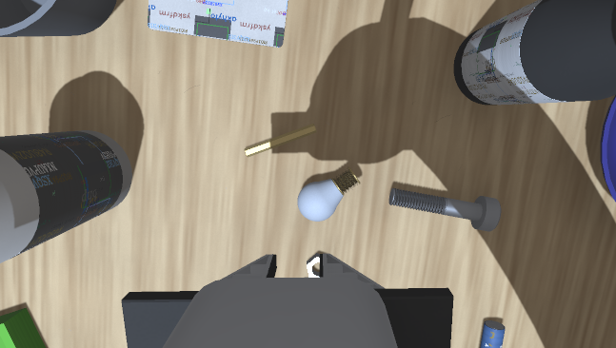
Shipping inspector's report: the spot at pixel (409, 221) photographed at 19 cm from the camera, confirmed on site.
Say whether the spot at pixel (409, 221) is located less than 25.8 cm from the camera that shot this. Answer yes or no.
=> yes
